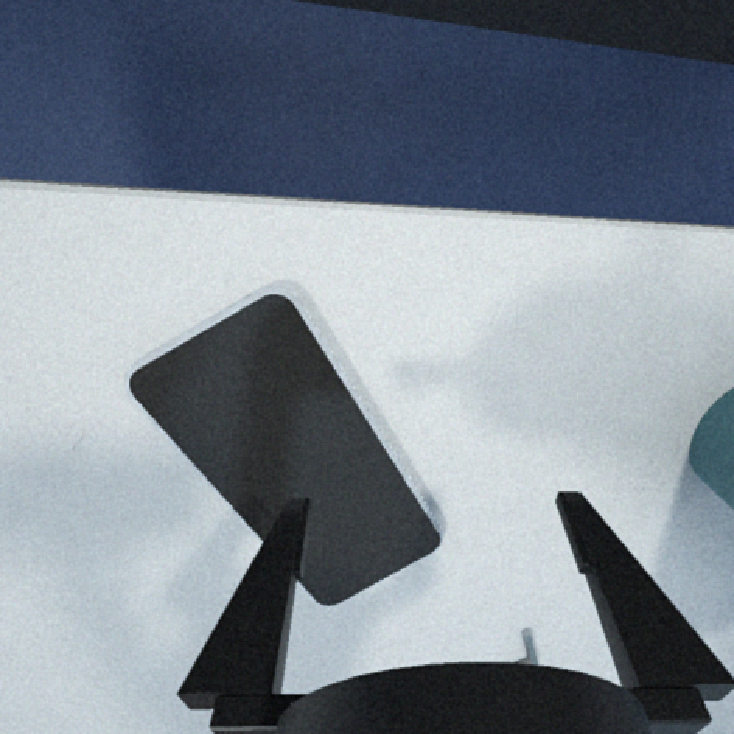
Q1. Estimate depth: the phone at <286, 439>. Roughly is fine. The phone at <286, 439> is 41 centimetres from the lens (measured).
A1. 41 centimetres

